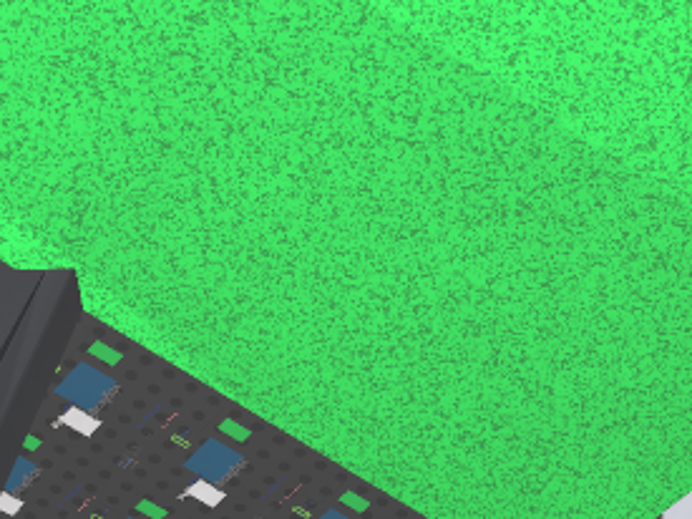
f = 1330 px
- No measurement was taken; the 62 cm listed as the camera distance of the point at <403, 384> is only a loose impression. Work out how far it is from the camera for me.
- 65.5 cm
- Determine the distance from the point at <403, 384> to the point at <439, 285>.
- 6.3 cm
